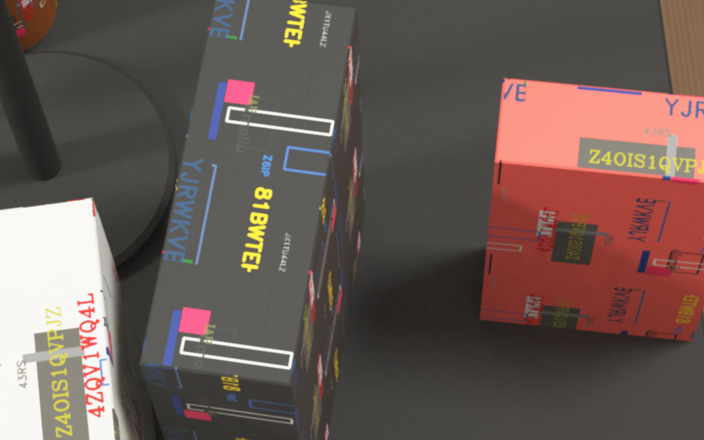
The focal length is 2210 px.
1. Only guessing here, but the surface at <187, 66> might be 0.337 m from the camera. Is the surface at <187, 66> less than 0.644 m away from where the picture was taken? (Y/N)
N
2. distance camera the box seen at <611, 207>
0.879 m
